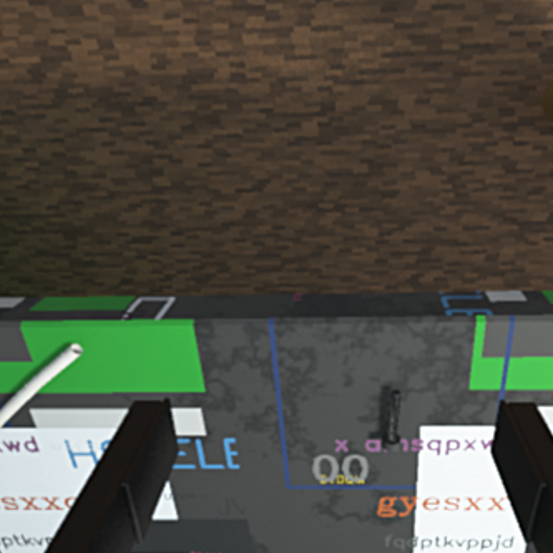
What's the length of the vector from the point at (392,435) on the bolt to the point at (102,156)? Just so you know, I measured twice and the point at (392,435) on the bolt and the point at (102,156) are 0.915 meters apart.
0.915 meters, as you mentioned.
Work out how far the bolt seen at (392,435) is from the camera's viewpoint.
That's 0.231 meters.
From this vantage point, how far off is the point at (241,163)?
That's 0.973 meters.
